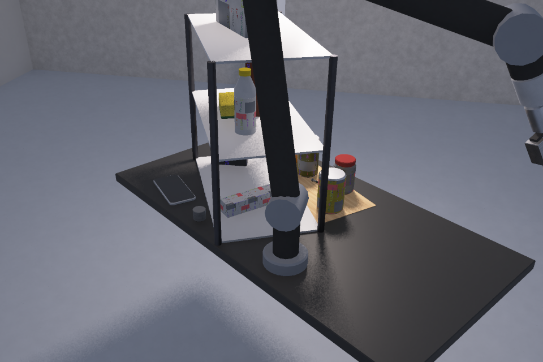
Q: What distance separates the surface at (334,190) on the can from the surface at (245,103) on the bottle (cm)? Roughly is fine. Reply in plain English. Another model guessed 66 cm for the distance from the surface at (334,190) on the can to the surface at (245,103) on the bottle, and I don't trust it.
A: As the crow flies, the surface at (334,190) on the can to the surface at (245,103) on the bottle is 34 cm.
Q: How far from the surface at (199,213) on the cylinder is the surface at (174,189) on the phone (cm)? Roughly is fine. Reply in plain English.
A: Between the surface at (174,189) on the phone and the surface at (199,213) on the cylinder, the distance is 18 cm.
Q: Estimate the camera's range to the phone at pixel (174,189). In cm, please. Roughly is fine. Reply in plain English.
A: The z-distance from the camera to the phone at pixel (174,189) is 154 cm.
